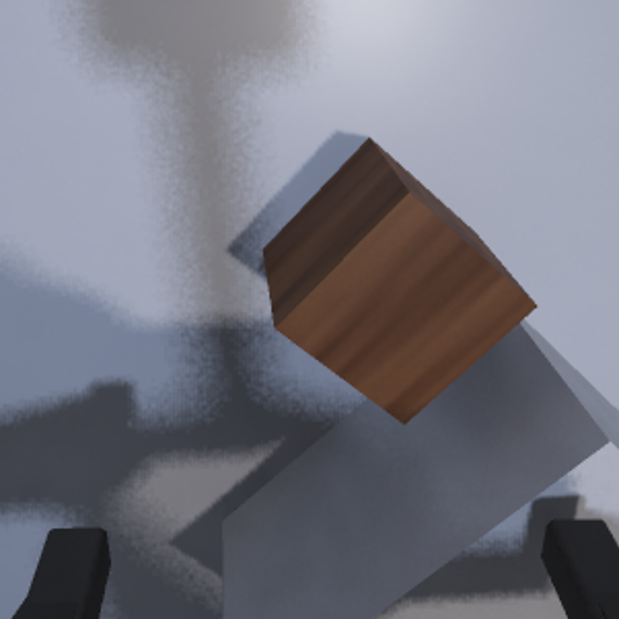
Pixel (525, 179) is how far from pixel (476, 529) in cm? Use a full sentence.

The vector from pixel (476, 529) to pixel (525, 179) has a length of 7.5 cm.

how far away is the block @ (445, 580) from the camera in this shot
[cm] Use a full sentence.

Relative to the camera, the block @ (445, 580) sits at a depth of 14 cm.

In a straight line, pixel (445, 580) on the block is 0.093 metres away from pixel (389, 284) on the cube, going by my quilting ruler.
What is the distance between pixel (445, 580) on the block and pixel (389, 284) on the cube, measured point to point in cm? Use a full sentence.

Going straight from pixel (445, 580) on the block to pixel (389, 284) on the cube covers 9.3 cm.

